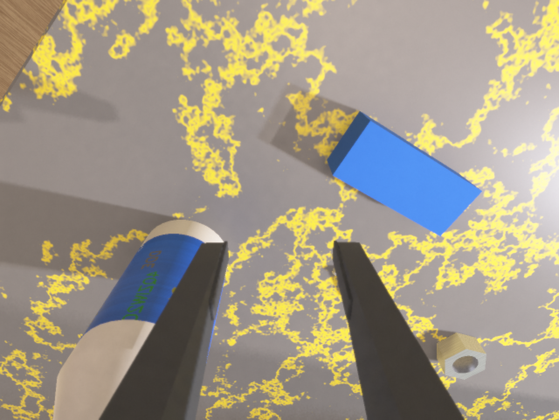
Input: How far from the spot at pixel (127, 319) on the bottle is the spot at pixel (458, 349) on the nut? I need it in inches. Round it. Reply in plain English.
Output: Between the spot at pixel (458, 349) on the nut and the spot at pixel (127, 319) on the bottle, the distance is 8in.
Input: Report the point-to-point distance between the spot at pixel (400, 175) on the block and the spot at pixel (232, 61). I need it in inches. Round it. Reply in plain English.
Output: Straight-line distance, the spot at pixel (400, 175) on the block to the spot at pixel (232, 61): 4in.
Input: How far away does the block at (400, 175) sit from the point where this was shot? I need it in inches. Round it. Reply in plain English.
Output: The block at (400, 175) has a depth from the camera of 6in.
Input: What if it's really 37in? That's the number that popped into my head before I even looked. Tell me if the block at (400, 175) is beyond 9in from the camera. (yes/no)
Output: no
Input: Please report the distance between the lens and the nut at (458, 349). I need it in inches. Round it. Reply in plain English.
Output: The distance between the lens and the nut at (458, 349) is 9in.
